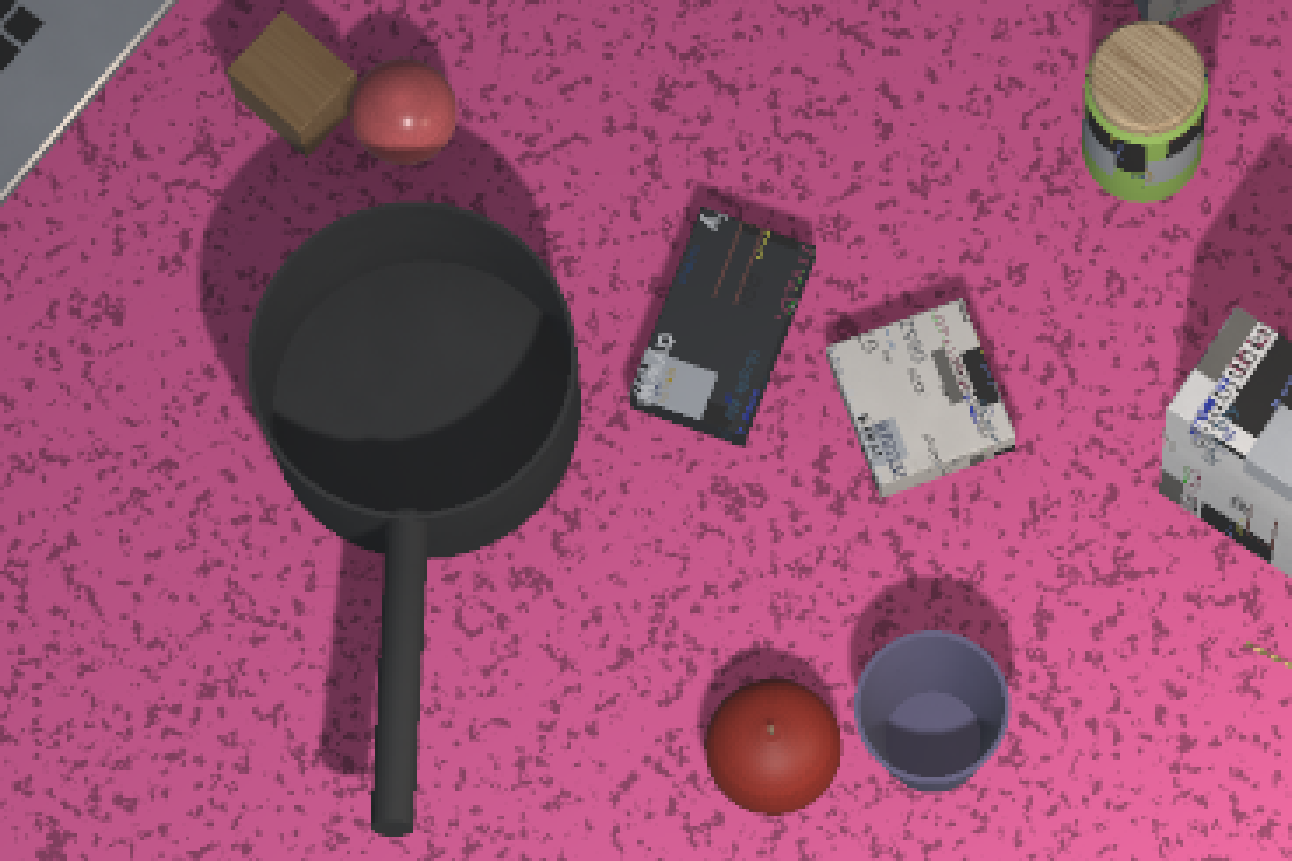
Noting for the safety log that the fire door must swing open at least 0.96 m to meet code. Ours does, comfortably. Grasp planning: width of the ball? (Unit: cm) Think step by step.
Depth ≈ 388.4 cm
Edges: (351, 110), (456, 110)
Apparent size = 456 - 351 = 105 px
Focal length ≈ 7400 px
Real size = depth * apparent size / focal length = 388.4 * 105 / 7400 = 5.5 cm
